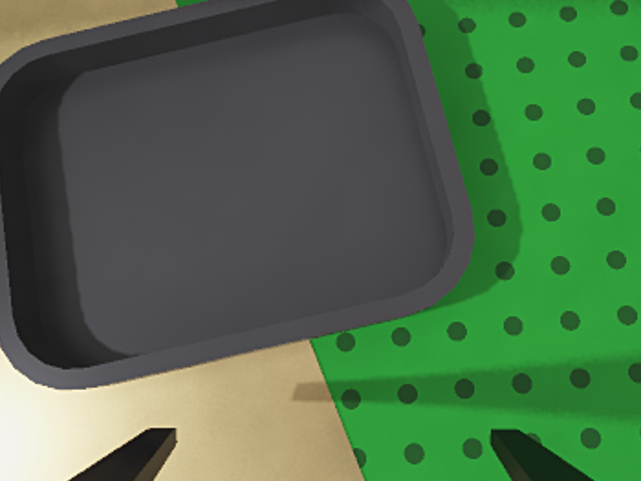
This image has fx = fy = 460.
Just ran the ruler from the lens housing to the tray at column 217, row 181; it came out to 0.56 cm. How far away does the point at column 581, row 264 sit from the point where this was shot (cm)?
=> 14.6 cm
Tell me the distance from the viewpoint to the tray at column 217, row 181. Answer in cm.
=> Roughly 16.3 cm. The 0.56 cm figure must have the wrong number or unit.
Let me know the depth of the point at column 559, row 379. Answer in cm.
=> 13.9 cm
